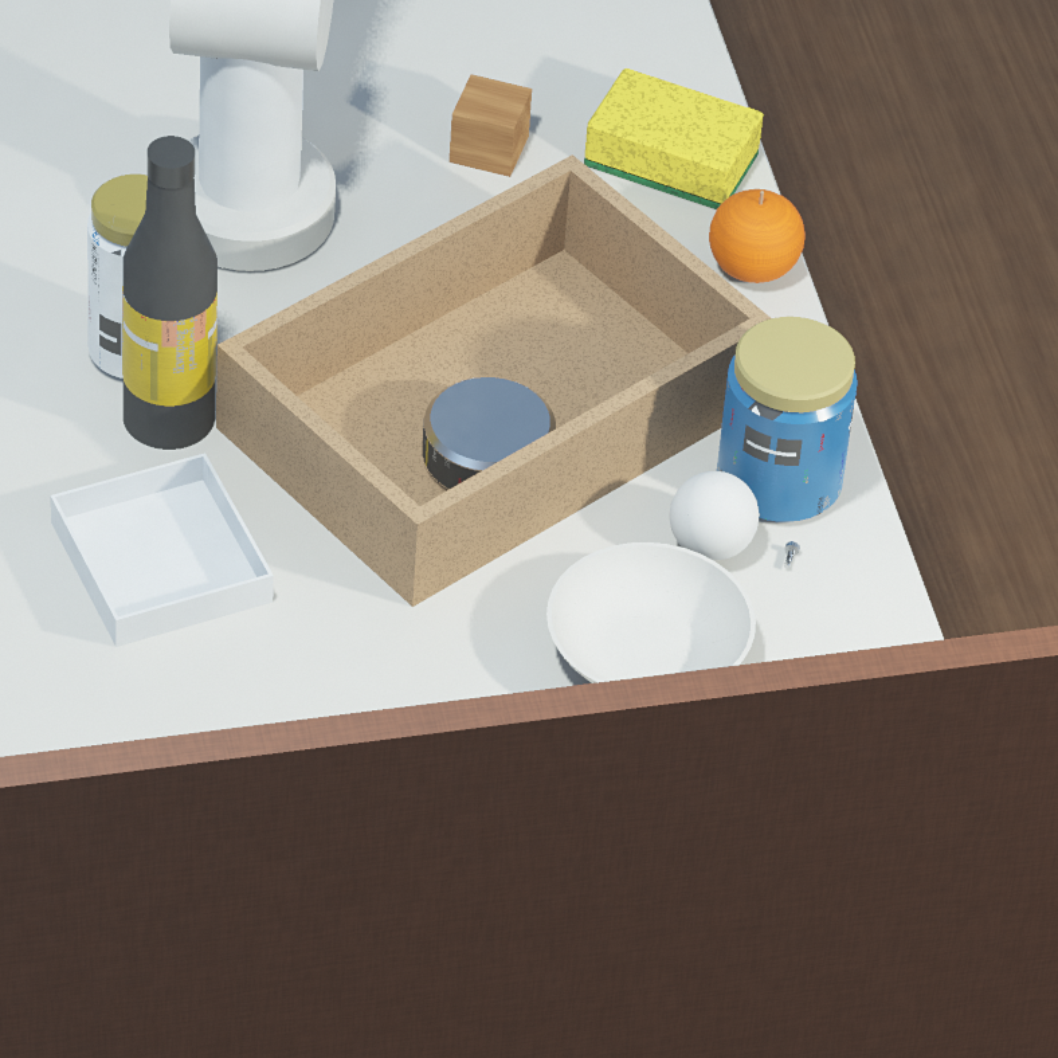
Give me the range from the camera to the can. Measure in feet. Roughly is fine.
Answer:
The depth is 11 feet.
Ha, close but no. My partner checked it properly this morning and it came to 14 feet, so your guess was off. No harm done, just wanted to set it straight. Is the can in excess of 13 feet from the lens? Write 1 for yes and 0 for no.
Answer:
1
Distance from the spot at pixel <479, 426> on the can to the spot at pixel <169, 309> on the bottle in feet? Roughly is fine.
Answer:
I get 1 foot.
